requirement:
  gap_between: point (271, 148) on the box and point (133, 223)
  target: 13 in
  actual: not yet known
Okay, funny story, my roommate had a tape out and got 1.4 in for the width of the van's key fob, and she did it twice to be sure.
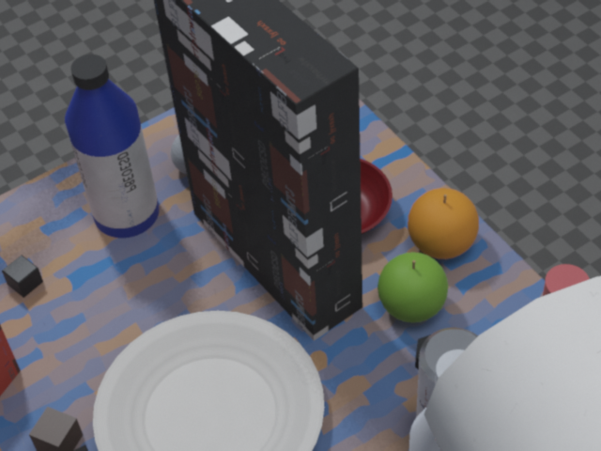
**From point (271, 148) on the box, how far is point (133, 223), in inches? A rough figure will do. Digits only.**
11

